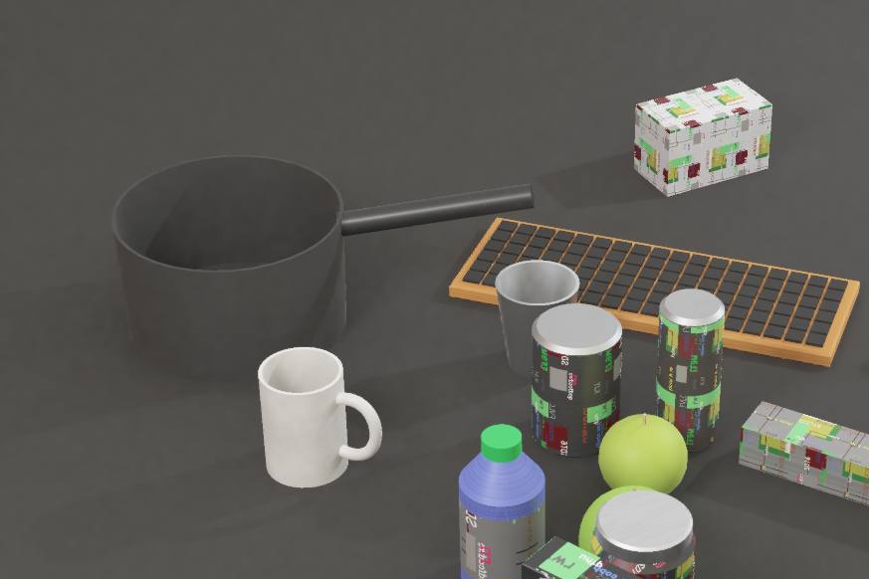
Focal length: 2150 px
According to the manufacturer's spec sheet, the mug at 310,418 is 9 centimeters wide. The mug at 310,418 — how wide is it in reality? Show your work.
Physical span ≈ 9.0 cm (your figure)
Answer: 9.0 cm
